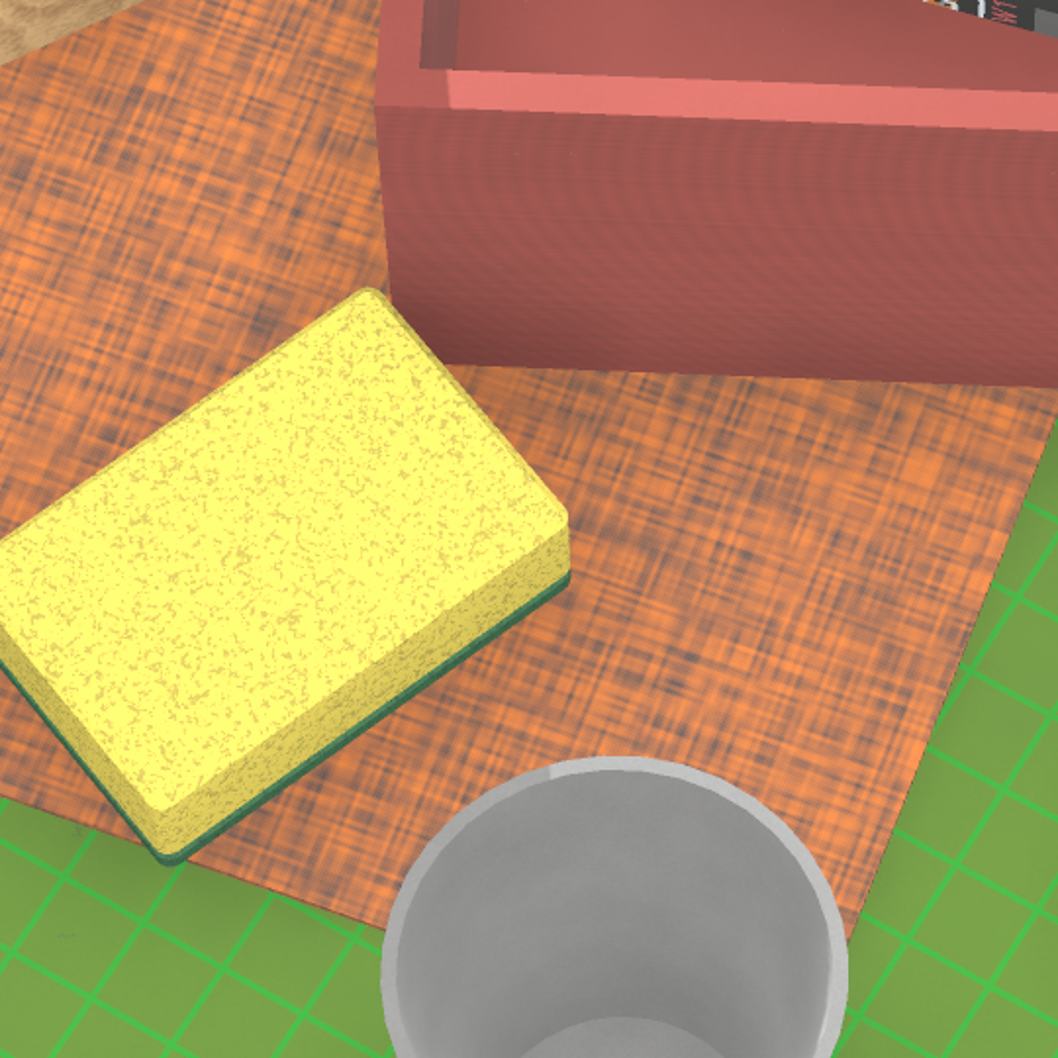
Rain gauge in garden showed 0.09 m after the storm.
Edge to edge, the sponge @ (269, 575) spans 0.08 m.
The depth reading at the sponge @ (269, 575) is 1.79 m.
